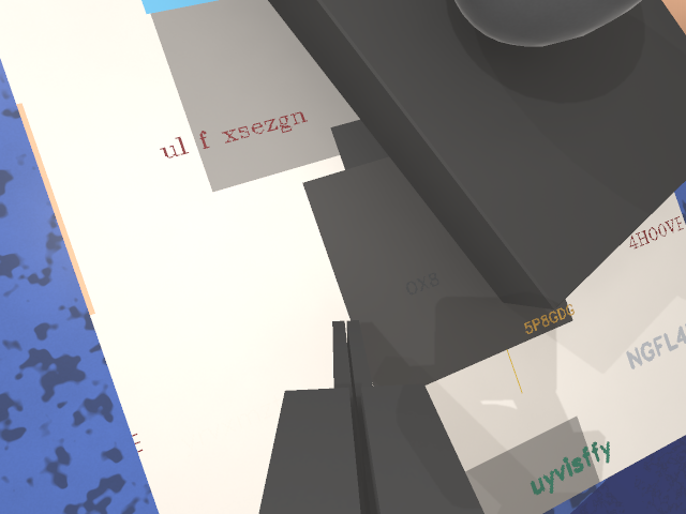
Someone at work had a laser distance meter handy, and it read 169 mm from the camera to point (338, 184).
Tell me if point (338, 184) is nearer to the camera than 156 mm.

nope

